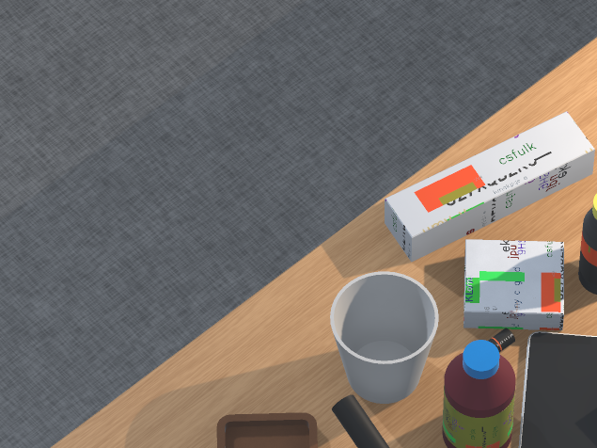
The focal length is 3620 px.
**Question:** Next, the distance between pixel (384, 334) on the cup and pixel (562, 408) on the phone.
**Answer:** 0.17m.

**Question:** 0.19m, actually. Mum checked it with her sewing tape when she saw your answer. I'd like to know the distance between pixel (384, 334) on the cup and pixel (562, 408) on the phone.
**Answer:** 0.19m.

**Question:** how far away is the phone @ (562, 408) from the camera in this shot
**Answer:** 3.49m.

